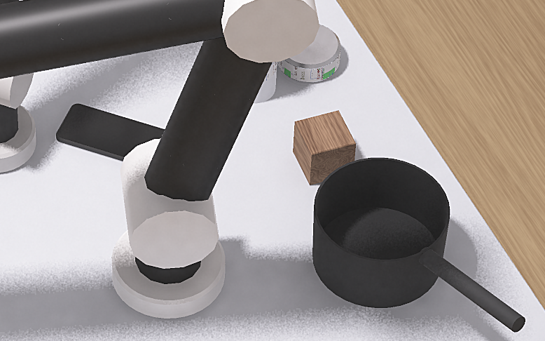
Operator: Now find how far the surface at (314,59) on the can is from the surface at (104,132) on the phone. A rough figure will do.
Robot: 30 cm.
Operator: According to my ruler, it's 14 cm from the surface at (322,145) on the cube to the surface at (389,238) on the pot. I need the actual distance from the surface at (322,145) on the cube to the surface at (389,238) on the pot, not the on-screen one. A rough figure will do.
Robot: 14 cm.
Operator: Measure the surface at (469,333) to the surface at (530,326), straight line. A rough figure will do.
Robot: 7 cm.
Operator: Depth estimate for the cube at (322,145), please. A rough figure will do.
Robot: 352 cm.
